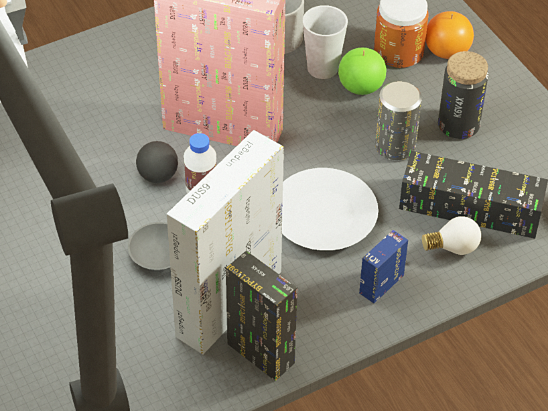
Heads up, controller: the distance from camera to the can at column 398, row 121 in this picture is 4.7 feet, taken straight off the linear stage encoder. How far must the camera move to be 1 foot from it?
3.7 feet
